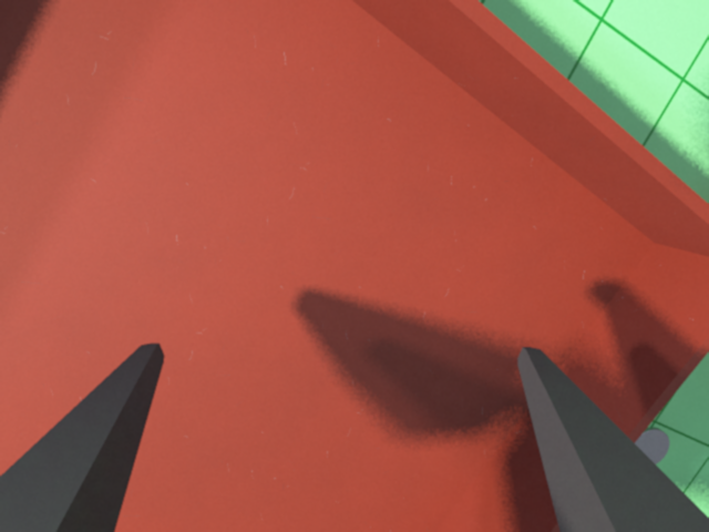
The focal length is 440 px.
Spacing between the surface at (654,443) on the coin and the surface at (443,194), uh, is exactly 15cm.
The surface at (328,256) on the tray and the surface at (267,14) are 7cm apart.
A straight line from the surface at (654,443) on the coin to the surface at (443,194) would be 15cm long.
